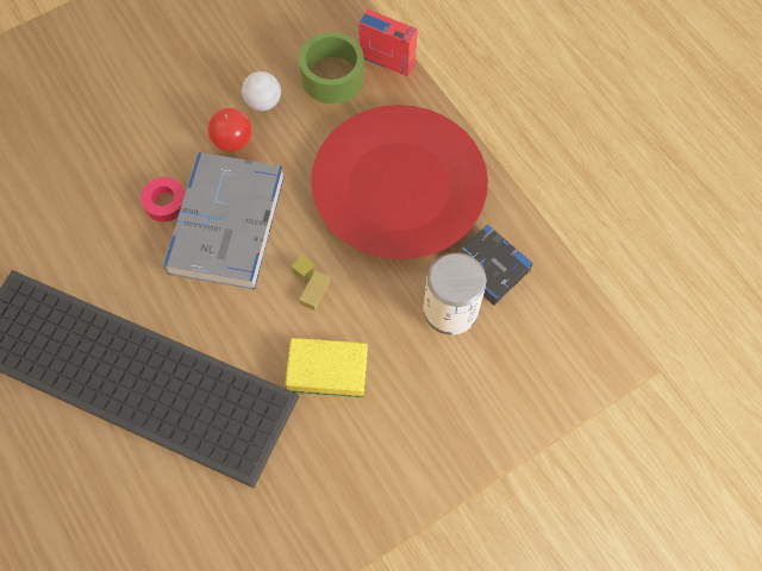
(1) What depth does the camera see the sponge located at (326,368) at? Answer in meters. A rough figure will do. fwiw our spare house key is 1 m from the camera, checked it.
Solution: 1.2 m
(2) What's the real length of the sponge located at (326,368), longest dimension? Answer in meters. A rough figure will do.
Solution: 0.1 m
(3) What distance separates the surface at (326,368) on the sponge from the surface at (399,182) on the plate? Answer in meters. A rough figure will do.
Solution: 0.3 m
